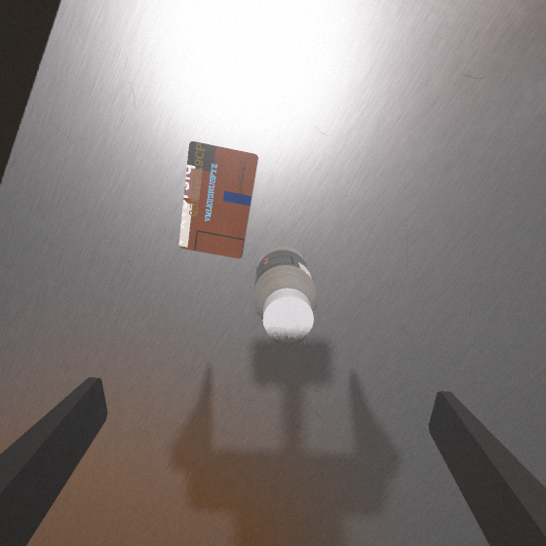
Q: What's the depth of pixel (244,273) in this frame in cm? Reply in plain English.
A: The camera is 27.9 cm from pixel (244,273).
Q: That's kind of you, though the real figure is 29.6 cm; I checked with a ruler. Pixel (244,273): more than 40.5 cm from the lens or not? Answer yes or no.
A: no
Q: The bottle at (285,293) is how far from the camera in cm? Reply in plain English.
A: The camera is 19.8 cm from the bottle at (285,293).
